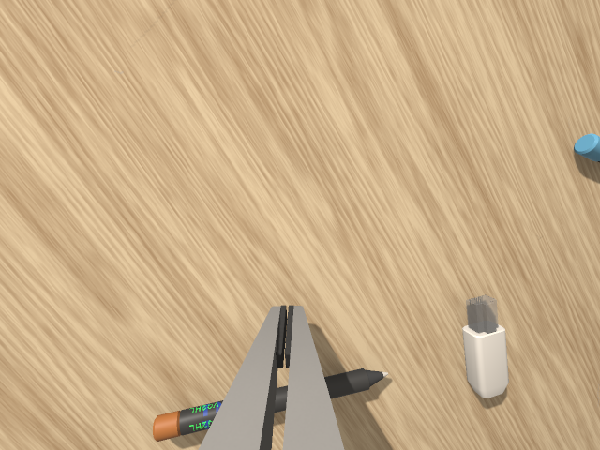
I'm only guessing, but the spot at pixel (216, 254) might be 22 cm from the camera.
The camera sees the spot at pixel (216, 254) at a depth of 12.5 cm.
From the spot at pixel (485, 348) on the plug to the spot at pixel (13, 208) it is 20.6 cm.
